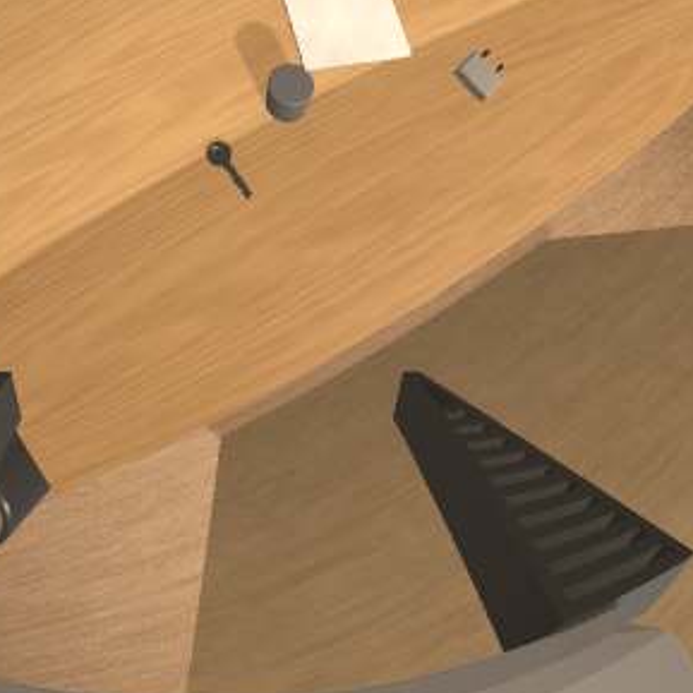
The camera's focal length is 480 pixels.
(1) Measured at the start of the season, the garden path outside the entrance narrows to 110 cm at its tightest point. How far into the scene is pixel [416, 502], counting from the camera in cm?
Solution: approximately 59.5 cm
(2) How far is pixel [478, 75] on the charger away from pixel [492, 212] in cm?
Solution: approximately 12.2 cm
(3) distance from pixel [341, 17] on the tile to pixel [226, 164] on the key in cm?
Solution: approximately 17 cm
